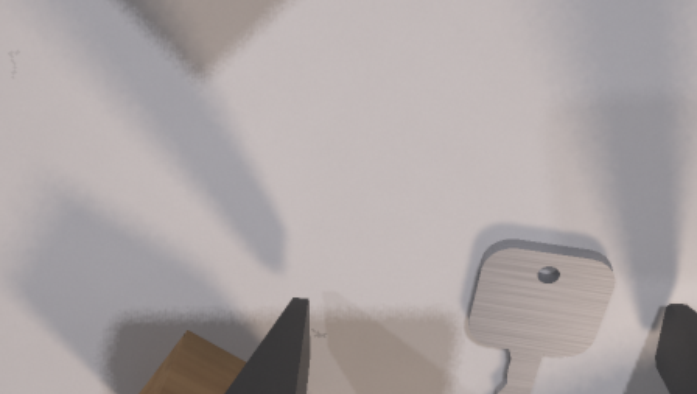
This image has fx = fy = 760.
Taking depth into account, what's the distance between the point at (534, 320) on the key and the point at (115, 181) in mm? 83 mm.
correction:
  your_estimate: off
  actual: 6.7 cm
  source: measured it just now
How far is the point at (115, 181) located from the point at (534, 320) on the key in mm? 67 mm.
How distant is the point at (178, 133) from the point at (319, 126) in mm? 21 mm.
